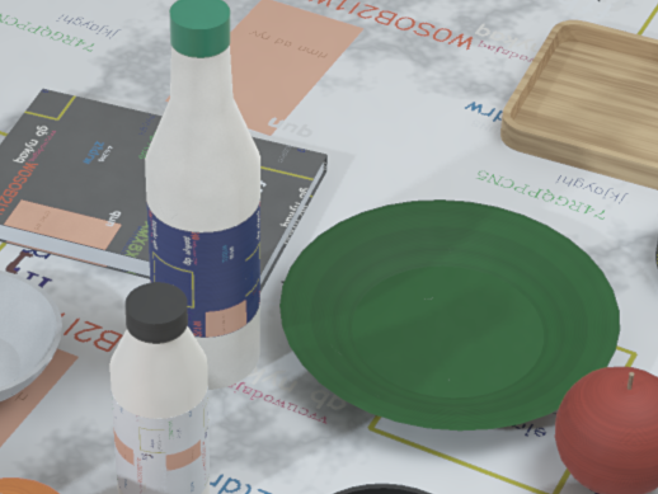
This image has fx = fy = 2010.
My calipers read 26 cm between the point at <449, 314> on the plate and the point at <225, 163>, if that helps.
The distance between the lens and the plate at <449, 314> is 149.4 cm.
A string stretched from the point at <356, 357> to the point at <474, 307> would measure 10.6 cm.
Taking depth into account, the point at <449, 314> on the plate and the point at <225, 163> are 26 cm apart.
